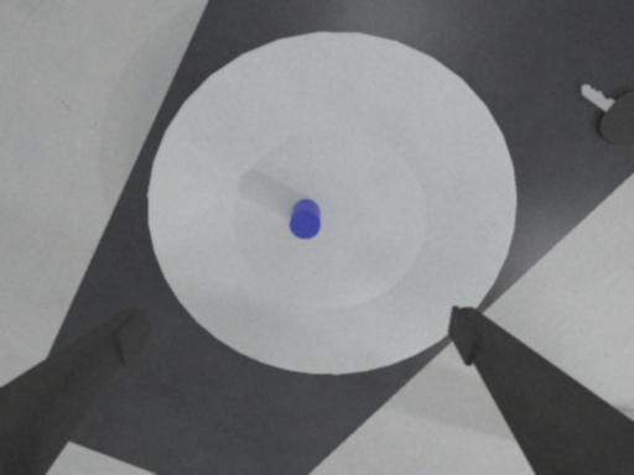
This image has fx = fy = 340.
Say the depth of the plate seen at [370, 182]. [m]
Roughly 0.206 metres.
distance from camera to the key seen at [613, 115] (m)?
About 0.191 metres.
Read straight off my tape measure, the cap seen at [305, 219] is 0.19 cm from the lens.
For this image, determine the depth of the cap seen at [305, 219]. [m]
About 0.193 metres, going by the photo. Is 0.19 cm a typo?
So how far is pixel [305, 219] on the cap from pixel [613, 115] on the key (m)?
The distance is about 0.183 metres.
